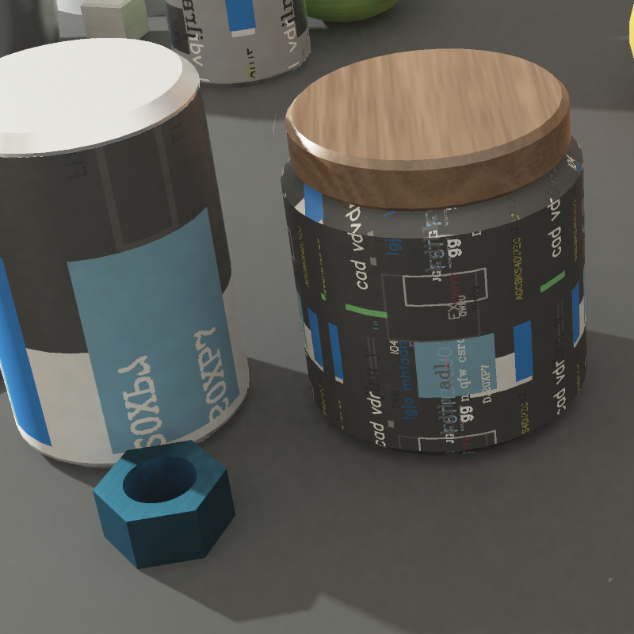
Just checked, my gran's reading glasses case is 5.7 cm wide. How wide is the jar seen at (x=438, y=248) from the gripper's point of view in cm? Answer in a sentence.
That'd be about 8.3 cm.
